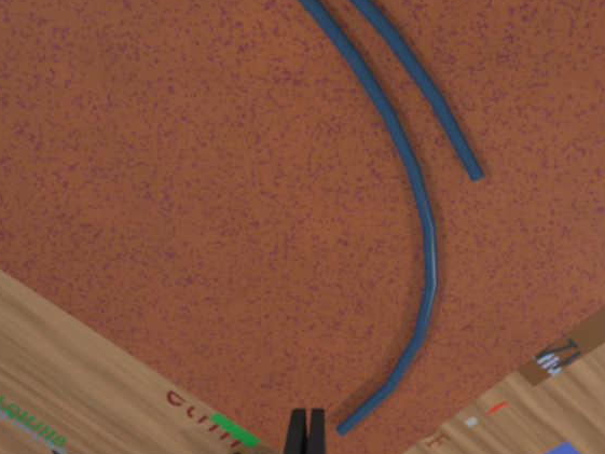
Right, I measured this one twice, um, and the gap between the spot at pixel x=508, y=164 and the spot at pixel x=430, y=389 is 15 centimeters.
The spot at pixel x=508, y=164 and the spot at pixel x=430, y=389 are 15 centimeters apart.
